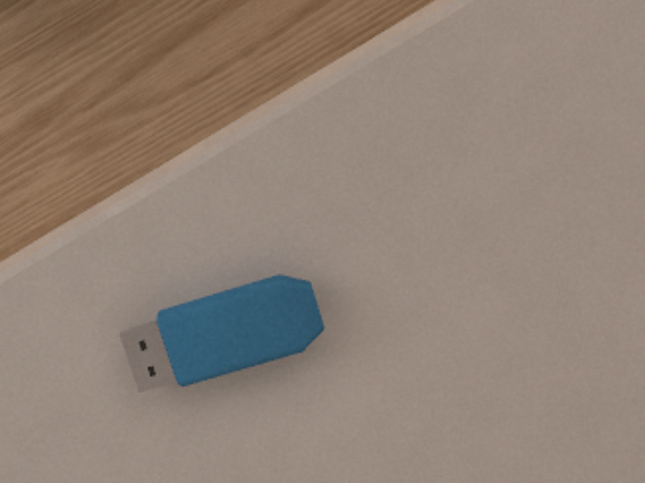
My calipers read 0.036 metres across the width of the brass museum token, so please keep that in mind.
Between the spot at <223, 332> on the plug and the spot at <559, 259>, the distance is 0.074 metres.
